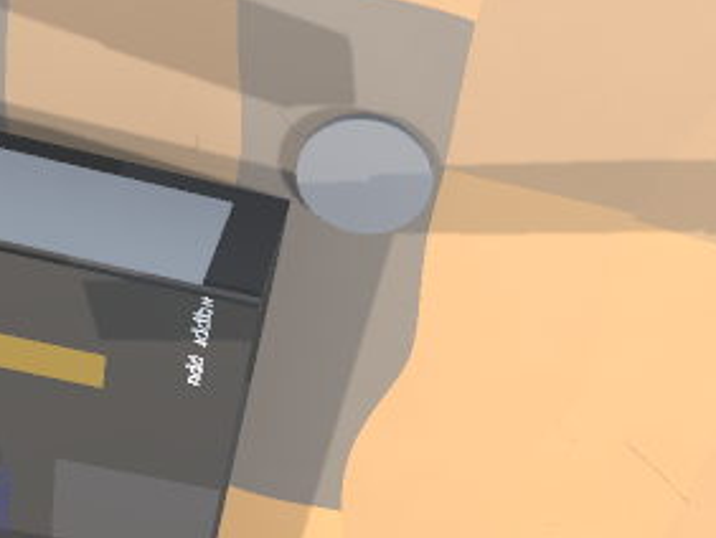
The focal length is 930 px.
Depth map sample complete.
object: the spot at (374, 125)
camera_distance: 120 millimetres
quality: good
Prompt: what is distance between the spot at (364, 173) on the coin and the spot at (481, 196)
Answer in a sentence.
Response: The direct distance between the spot at (364, 173) on the coin and the spot at (481, 196) works out to 17 millimetres.

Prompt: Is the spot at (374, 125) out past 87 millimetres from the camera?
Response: yes

